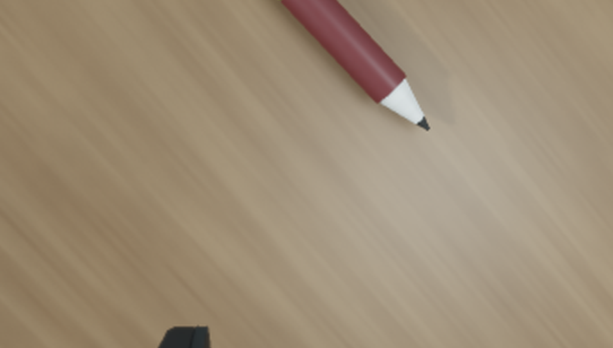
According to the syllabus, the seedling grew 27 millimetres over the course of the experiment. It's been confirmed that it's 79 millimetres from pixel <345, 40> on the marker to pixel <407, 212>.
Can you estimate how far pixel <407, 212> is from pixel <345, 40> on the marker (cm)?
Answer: 7.9 centimetres
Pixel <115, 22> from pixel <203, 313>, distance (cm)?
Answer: 12.1 centimetres
